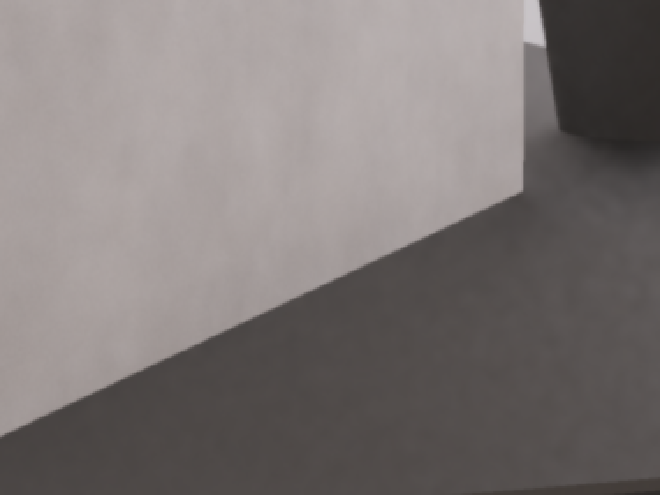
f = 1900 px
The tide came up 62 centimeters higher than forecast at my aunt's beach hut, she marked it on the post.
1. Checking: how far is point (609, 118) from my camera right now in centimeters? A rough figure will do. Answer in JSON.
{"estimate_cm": 89}
